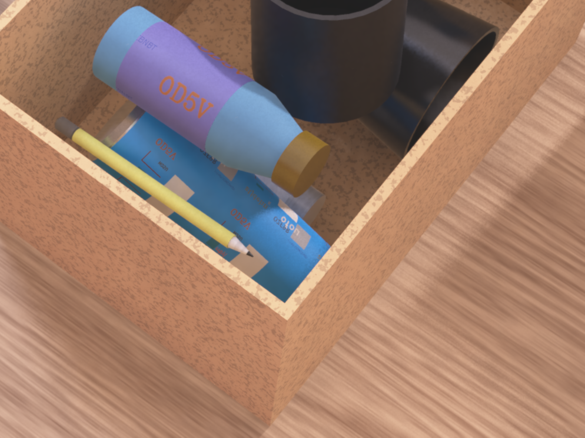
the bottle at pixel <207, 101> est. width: 4.1cm
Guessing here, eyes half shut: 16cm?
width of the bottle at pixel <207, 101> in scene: 4.1cm
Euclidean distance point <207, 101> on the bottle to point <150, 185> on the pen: 5.7cm
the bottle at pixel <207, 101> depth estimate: 77.5cm
